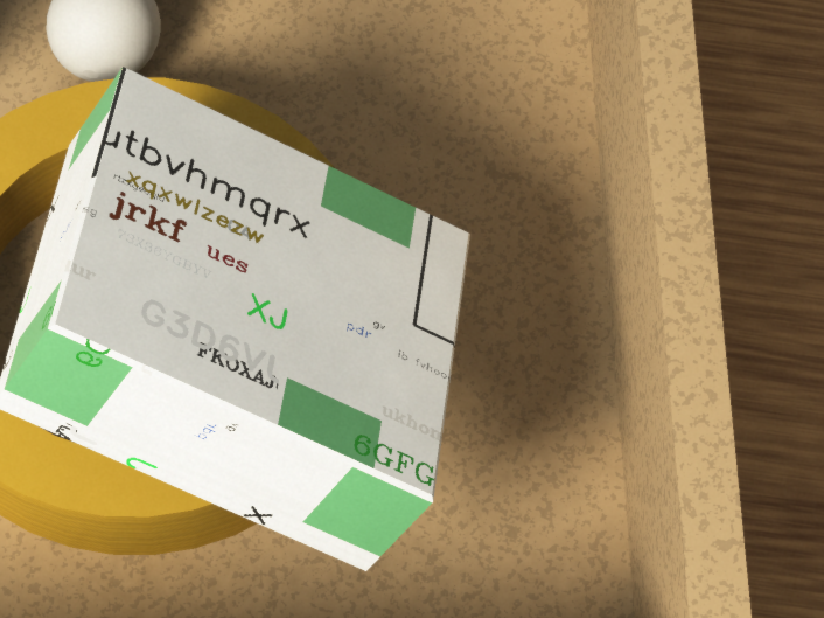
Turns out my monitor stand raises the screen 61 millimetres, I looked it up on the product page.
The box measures 88 millimetres across.
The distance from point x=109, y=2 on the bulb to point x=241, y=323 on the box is 120 millimetres.
